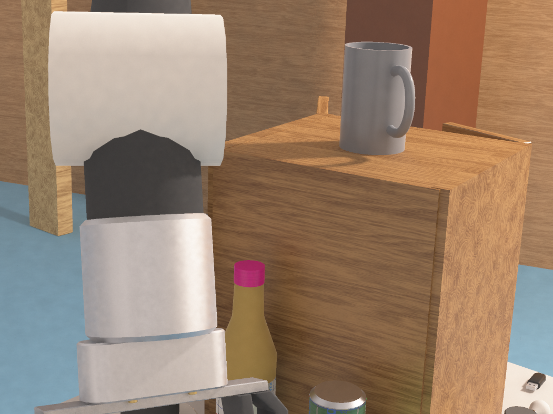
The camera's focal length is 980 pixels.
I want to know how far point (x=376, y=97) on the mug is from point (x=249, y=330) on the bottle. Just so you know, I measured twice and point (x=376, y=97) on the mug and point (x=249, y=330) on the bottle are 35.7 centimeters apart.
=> Between point (x=376, y=97) on the mug and point (x=249, y=330) on the bottle, the distance is 35.7 centimeters.
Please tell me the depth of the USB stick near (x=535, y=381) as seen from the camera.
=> The depth at the USB stick near (x=535, y=381) is 166.7 centimeters.
